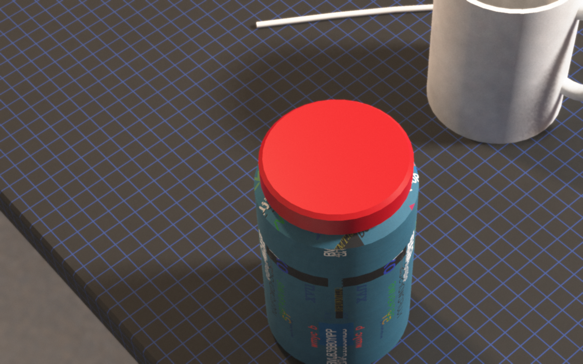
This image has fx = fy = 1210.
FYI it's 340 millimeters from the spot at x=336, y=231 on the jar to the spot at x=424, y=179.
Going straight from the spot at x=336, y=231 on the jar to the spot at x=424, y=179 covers 340 millimeters.
